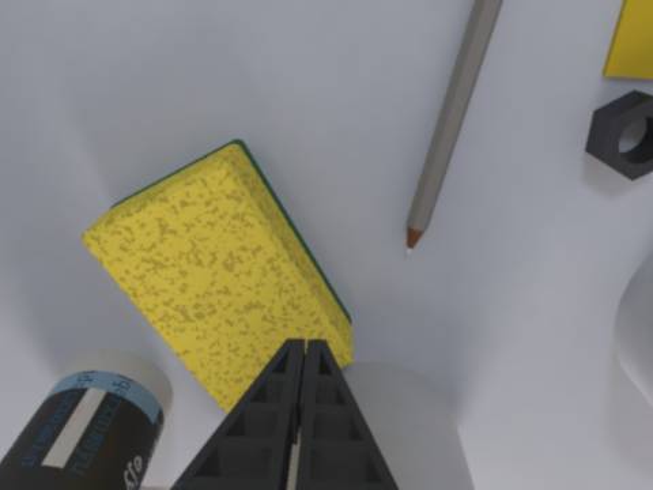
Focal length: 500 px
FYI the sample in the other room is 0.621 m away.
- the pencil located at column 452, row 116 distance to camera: 0.171 m
